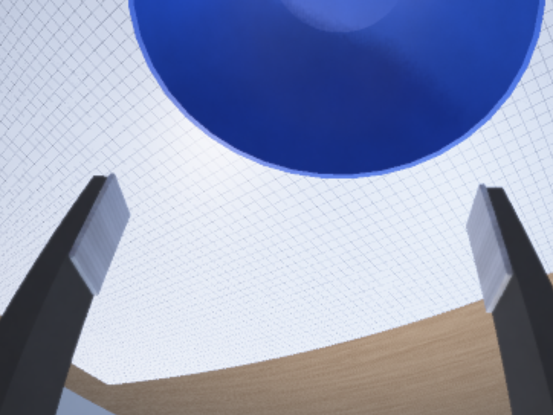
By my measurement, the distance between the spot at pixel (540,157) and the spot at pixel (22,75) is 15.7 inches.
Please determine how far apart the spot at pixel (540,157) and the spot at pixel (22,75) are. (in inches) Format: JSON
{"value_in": 15.7}

